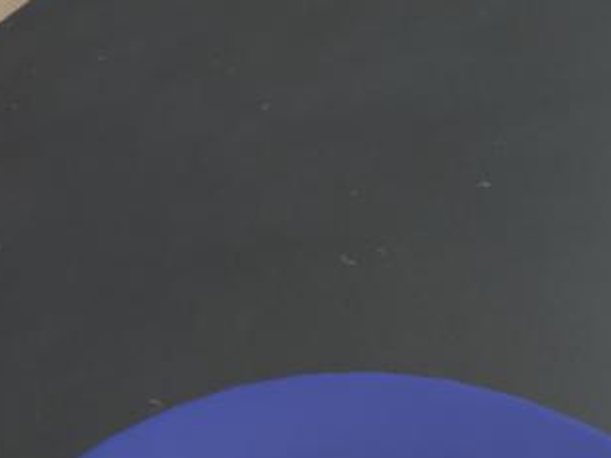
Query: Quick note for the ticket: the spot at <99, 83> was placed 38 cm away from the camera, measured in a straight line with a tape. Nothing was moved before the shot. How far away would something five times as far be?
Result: 190 cm
